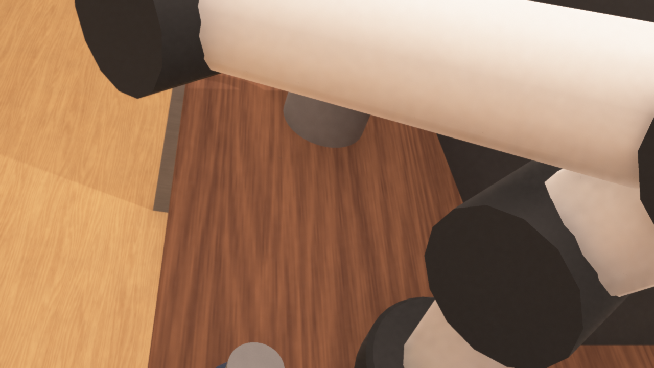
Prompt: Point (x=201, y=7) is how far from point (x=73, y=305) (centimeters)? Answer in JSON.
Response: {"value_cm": 99.3}

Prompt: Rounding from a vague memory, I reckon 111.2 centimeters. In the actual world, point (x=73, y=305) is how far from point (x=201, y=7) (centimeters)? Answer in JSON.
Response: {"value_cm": 99.3}

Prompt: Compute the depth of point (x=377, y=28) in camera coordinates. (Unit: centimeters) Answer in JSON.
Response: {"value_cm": 33.7}

